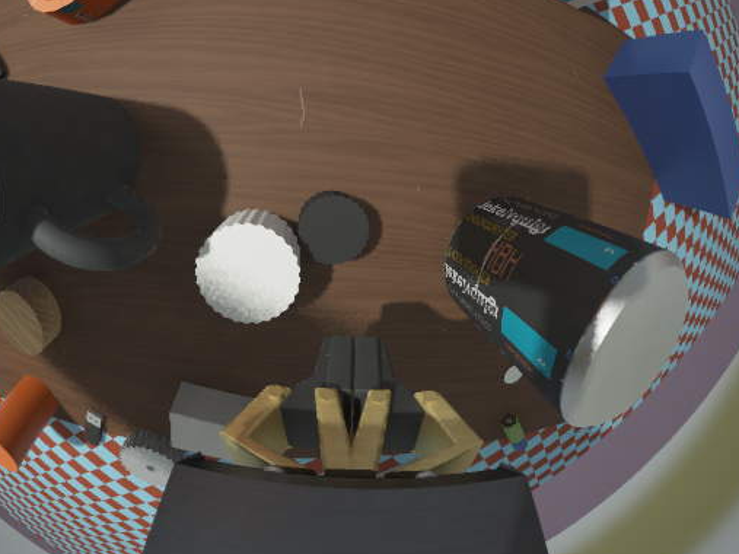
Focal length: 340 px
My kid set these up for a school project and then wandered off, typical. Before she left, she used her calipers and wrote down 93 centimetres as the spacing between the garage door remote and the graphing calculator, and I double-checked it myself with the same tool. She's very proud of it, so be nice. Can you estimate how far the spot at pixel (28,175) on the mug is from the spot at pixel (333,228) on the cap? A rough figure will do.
12 centimetres
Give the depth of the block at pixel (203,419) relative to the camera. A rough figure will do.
16 centimetres
